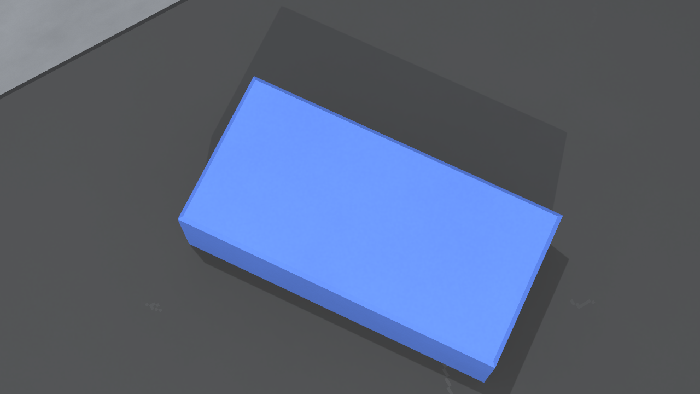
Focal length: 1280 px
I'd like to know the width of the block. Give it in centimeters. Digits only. 4.4
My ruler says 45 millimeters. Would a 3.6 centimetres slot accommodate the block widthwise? no
